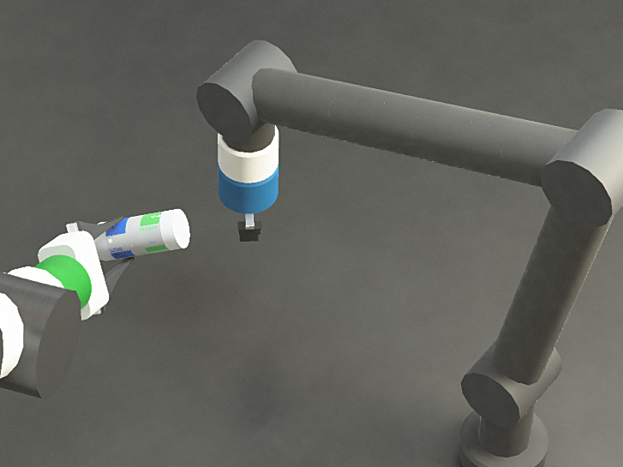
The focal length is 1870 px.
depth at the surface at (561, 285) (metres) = 1.93
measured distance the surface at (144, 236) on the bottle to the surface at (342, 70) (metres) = 0.73
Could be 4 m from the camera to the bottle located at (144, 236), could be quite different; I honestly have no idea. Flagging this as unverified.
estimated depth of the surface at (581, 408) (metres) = 2.3
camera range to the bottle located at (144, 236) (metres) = 2.05
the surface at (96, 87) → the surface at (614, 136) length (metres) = 1.07
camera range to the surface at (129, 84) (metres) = 2.68
